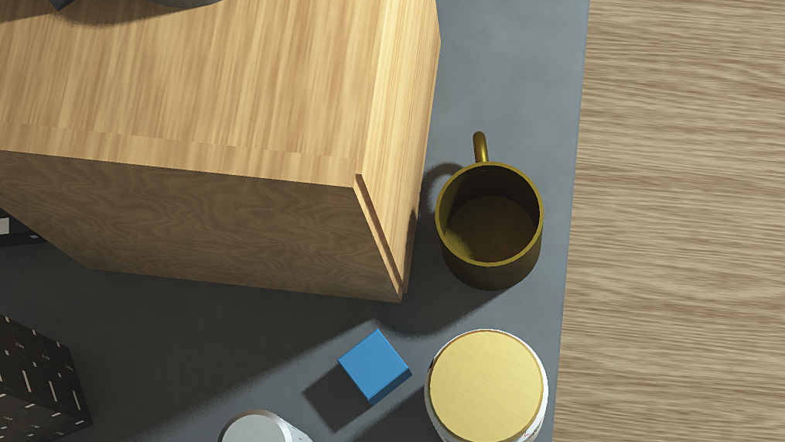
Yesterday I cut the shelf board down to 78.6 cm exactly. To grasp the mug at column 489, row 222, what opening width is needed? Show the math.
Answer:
Distance ≈ 99.0 cm
Edges: (442, 189), (540, 247)
Size in pixels = √((540 − 442)² + (247 − 189)²) = 114 px
Focal length ≈ 1290 px
Physical size = distance × size in pixels / focal length = 99.0 × 114 / 1290 = 8.7 cm
